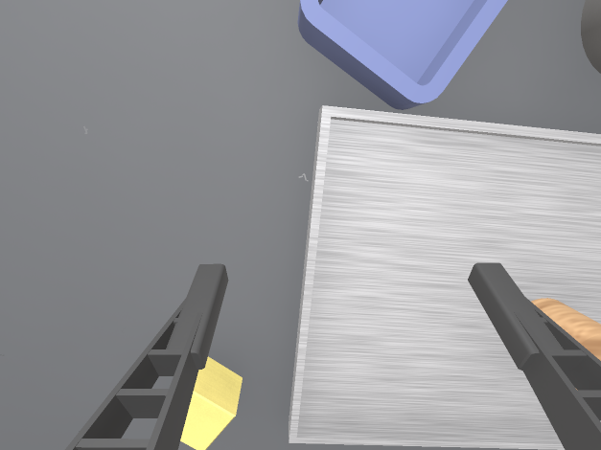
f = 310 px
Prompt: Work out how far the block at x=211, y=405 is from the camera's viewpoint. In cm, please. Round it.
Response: Measured from the camera, the block at x=211, y=405 is 16 cm away.

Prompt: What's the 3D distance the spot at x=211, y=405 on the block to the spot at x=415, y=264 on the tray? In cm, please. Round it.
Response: In the real scene, the spot at x=211, y=405 on the block and the spot at x=415, y=264 on the tray are separated by 13 cm, point to point.

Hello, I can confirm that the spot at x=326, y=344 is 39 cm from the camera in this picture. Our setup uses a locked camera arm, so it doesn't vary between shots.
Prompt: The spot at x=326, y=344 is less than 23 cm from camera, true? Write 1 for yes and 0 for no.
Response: 0

